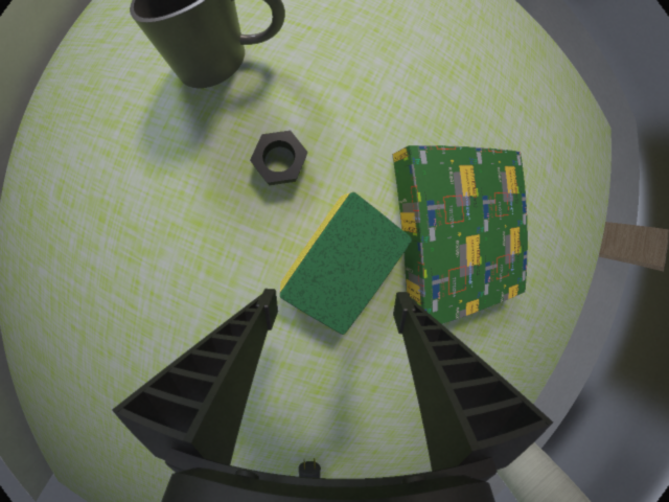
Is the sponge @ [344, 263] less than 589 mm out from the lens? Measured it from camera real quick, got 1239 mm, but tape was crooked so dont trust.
yes
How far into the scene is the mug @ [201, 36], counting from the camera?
107 mm.
